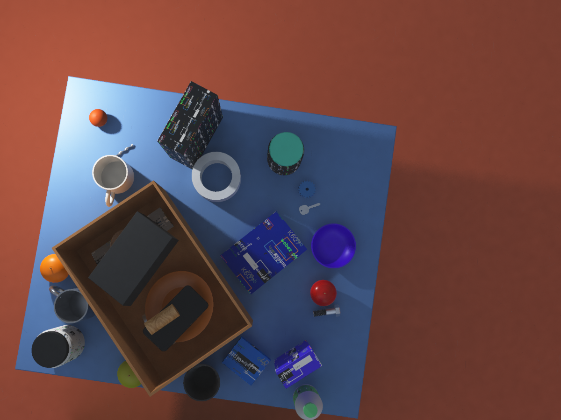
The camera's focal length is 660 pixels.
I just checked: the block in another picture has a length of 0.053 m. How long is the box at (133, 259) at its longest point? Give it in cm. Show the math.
Depth ≈ 140.8 cm
Edge pixels: (108, 293), (158, 225)
Span in the image = sqrt((158 - 108)^2 + (293 - 225)^2) = 84 px
True span = depth * span in the image / focal length = 140.8 * 84 / 660 = 17.9 cm
